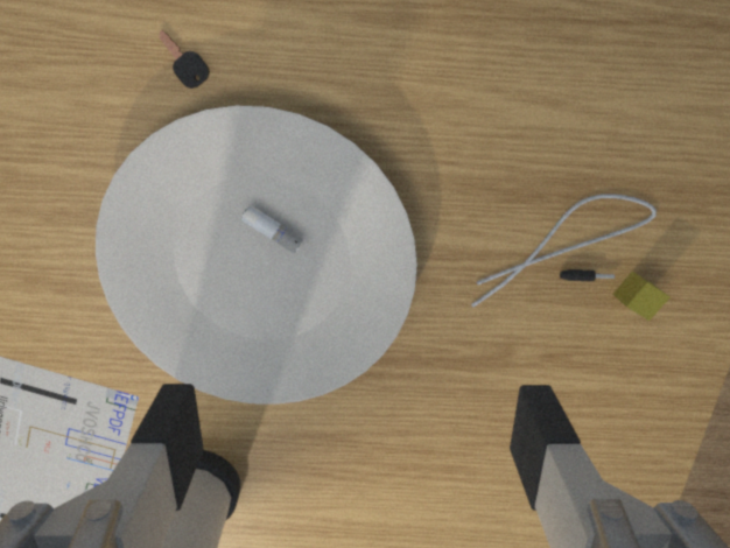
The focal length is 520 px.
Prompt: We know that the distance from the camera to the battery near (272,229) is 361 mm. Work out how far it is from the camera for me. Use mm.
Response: 361 mm

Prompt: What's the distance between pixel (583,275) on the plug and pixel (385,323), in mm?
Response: approx. 151 mm

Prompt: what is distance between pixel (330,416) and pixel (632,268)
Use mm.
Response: approx. 267 mm

